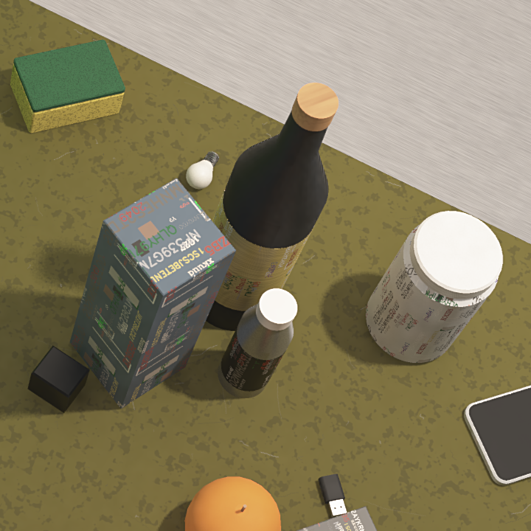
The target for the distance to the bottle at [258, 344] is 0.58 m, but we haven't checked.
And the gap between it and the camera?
1.27 m

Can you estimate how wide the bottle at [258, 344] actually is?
0.04 m

